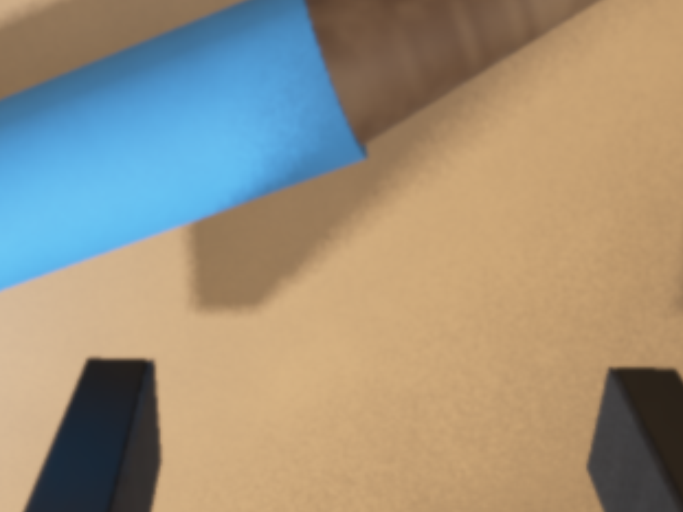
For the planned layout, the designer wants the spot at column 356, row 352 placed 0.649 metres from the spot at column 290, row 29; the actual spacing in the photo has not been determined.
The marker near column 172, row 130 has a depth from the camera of 0.082 metres.
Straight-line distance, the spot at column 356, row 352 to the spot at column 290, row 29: 0.052 metres.
